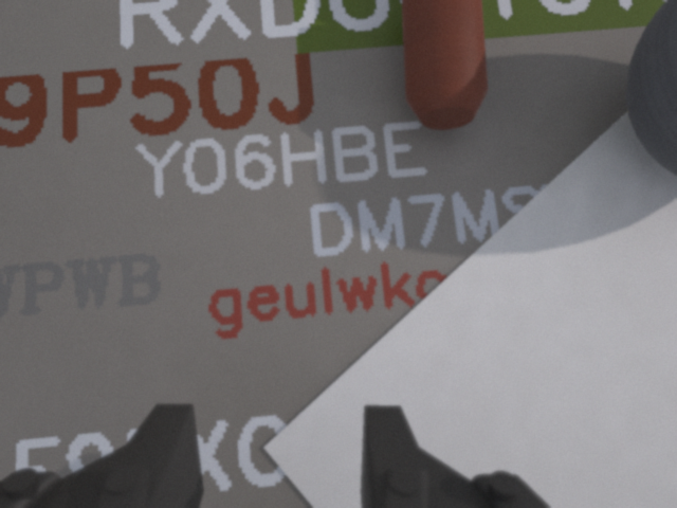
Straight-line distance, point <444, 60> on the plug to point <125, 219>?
Approximately 3.8in

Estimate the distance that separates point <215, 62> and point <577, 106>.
Approximately 4.3in

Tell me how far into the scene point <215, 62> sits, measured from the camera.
Approximately 6in

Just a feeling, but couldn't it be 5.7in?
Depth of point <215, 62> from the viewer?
Approximately 6in

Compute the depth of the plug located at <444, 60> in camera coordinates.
Approximately 5.1in

